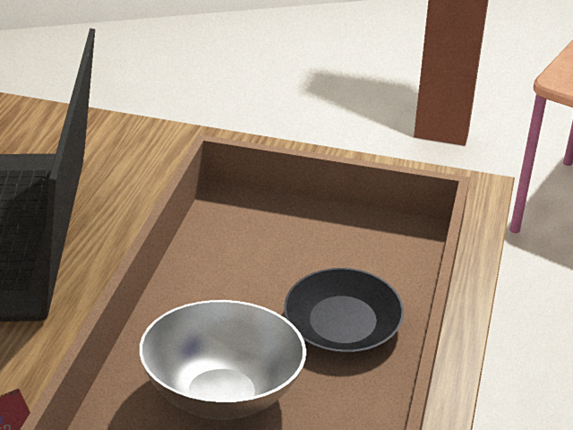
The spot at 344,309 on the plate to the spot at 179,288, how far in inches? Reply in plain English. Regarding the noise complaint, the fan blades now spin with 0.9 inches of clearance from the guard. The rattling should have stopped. Around 8.6 inches.
